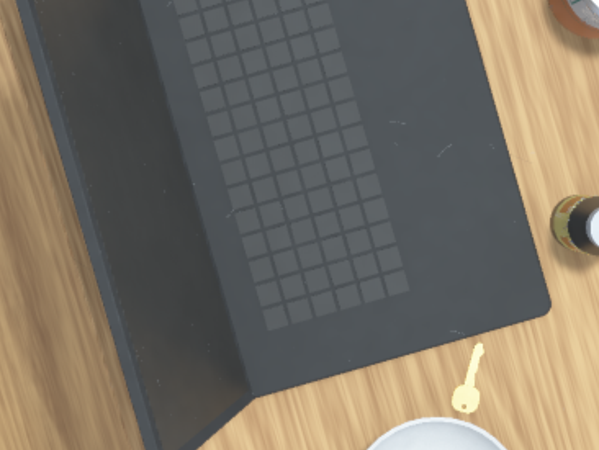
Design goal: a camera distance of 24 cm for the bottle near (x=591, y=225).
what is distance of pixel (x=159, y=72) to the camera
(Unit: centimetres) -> Roughly 110.6 centimeters
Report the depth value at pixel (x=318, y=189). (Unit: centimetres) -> Roughly 111.5 centimeters
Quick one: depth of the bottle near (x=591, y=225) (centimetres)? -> Roughly 102.4 centimeters
